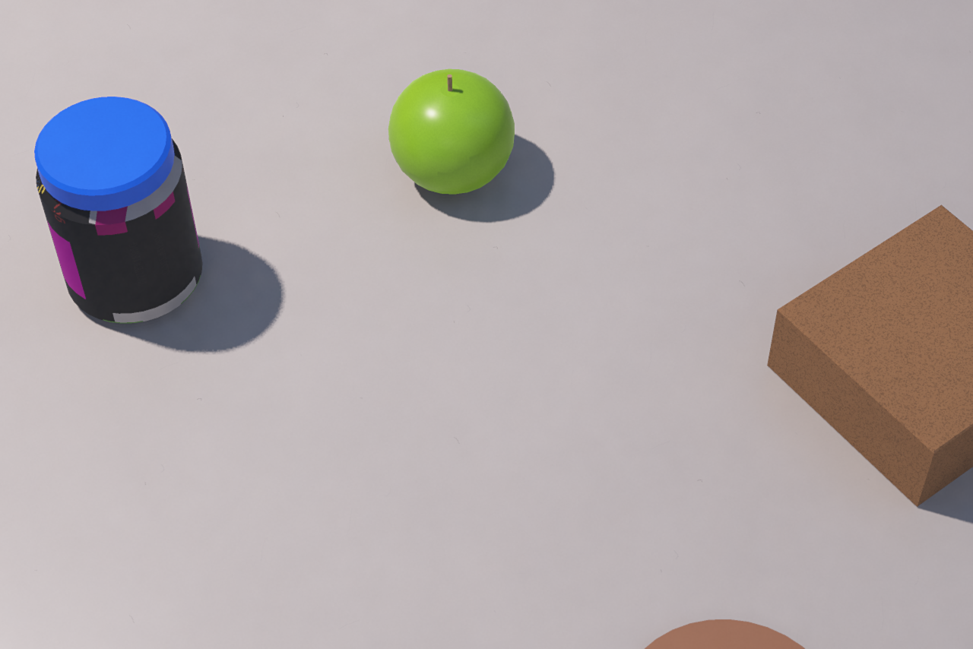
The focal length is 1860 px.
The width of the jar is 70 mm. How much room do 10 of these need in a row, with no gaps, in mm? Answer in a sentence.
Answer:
It works out to 700 mm.
